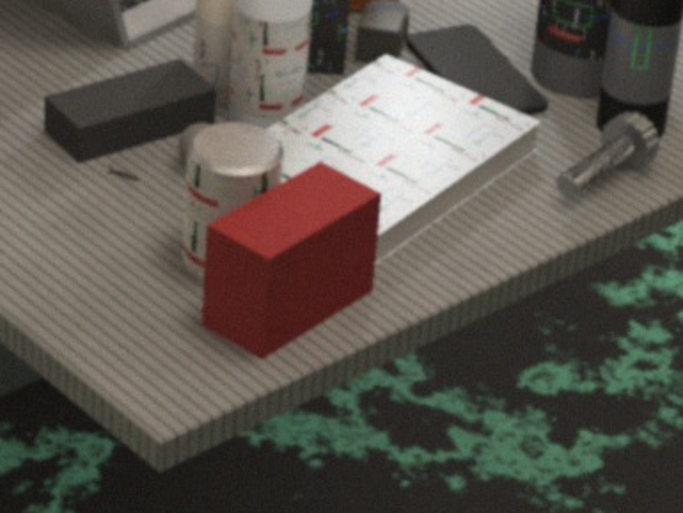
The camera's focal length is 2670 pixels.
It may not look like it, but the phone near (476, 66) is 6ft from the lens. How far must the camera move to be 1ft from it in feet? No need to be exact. 5ft
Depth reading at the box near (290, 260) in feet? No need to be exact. 5ft
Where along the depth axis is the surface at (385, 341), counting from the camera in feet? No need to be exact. 5ft
